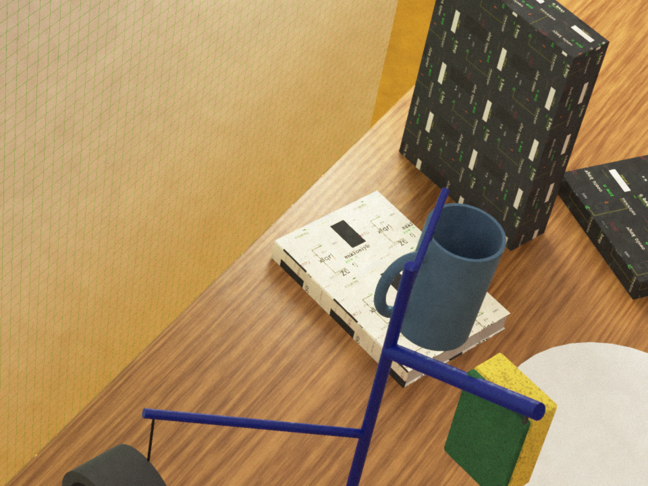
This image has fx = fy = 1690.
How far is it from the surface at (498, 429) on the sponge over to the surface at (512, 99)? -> 0.61 metres
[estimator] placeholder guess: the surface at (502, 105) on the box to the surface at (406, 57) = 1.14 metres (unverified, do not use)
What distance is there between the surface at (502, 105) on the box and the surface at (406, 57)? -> 1.67 metres
